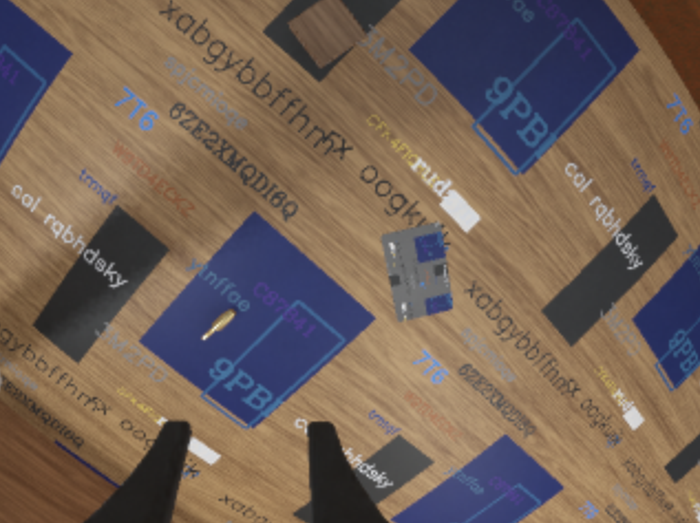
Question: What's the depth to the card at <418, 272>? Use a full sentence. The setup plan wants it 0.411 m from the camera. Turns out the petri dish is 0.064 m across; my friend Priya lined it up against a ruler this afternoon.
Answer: Along the camera's viewing axis, the card at <418, 272> is 0.453 m out.

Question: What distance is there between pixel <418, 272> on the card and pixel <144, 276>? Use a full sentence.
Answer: The 3D distance between pixel <418, 272> on the card and pixel <144, 276> comes to 0.247 m.

